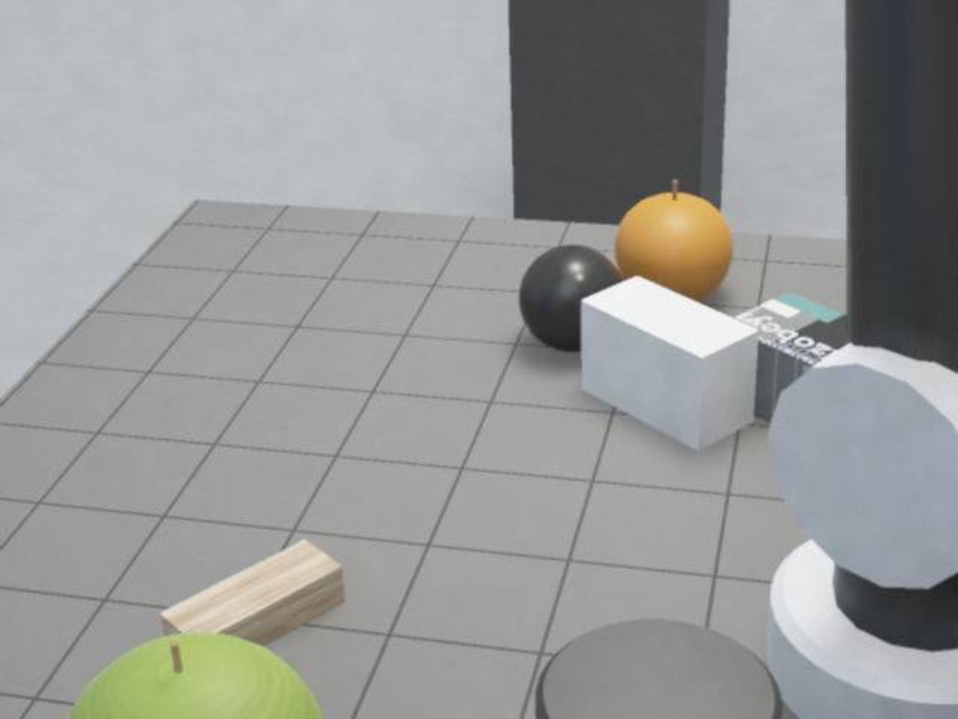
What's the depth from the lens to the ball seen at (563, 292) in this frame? 73.4 cm
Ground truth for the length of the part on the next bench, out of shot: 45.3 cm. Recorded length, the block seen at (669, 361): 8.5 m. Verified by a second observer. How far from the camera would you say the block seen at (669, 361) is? 67.8 cm
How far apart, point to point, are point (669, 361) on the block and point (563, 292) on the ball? 7.8 cm
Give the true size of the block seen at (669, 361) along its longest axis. I think there's been a mix-up: it looks like 8.5 cm, not 8.5 m.
